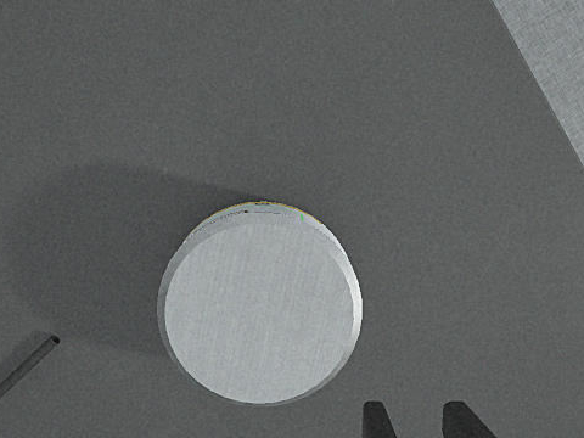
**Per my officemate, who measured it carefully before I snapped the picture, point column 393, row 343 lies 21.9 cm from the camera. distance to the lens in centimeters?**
Relative to the camera, point column 393, row 343 sits at a depth of 21.9 cm.

